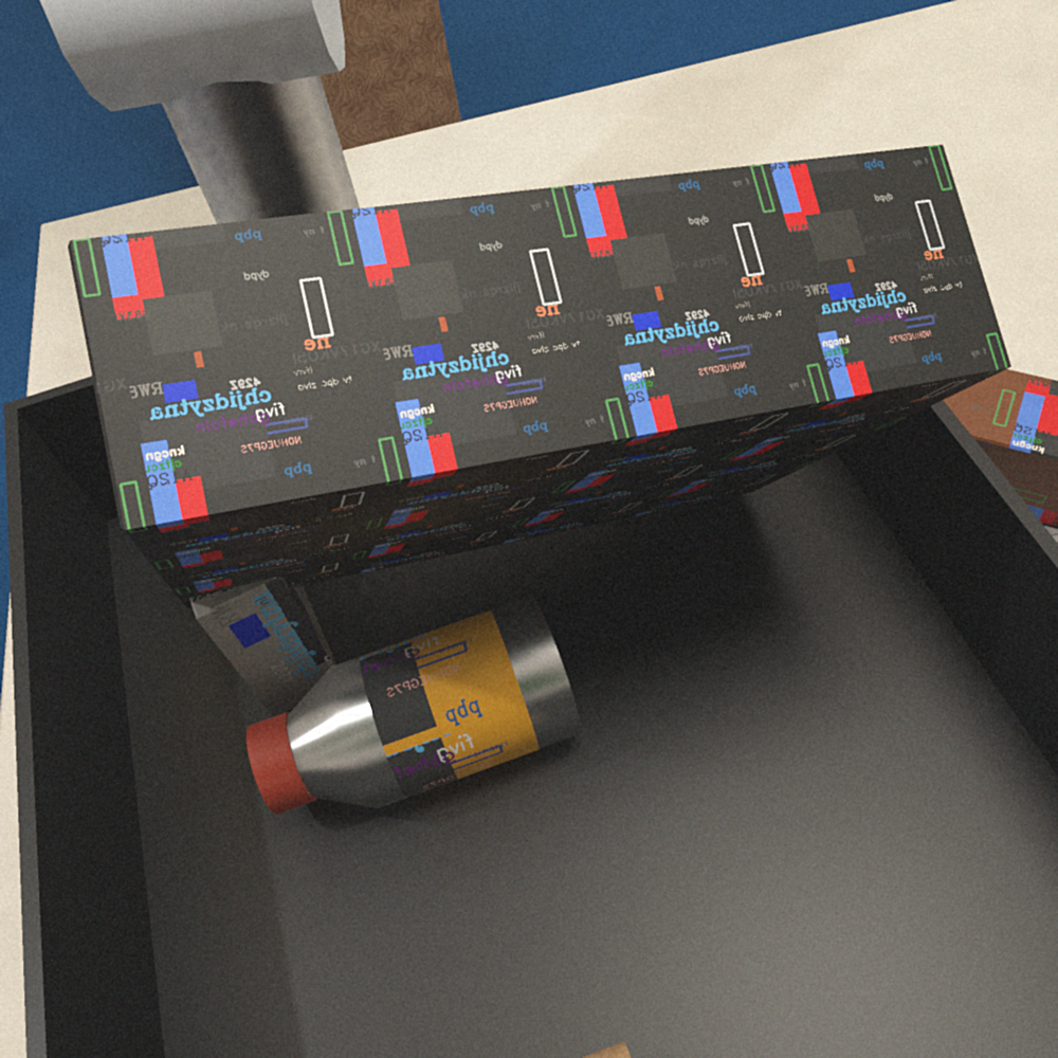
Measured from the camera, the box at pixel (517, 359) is 22.4 cm away.
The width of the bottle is 4.6 cm.
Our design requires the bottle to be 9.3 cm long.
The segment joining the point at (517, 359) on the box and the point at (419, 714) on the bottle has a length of 13.3 cm.
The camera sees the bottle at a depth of 31.2 cm.
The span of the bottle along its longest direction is 10.2 cm.
